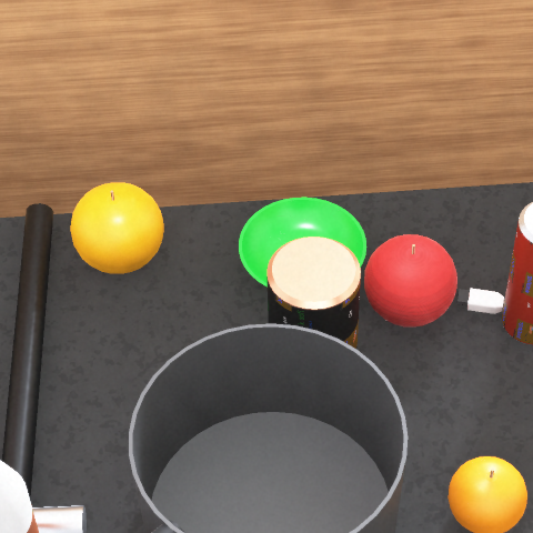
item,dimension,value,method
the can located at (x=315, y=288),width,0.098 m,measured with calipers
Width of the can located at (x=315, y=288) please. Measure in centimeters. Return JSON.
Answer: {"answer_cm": 9.8}
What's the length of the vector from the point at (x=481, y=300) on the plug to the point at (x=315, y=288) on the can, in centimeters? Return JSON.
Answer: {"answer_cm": 25.4}
